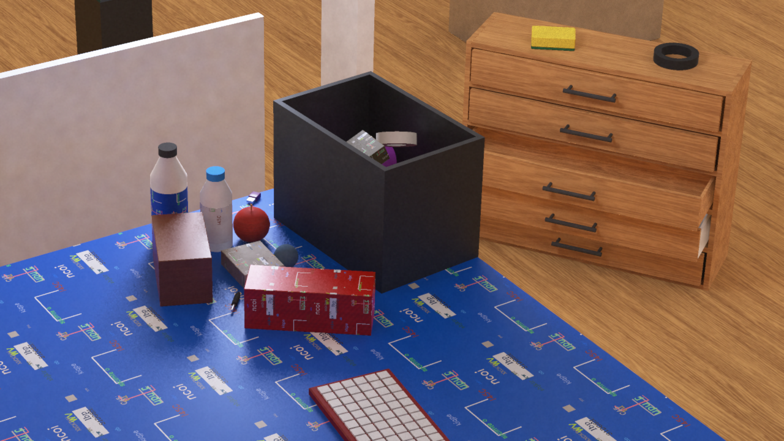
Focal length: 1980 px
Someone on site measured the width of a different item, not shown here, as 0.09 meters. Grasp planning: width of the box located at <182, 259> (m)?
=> I'd put it at 0.09 meters.
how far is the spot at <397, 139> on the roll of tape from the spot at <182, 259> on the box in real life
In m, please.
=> Roughly 0.41 meters in a straight line.
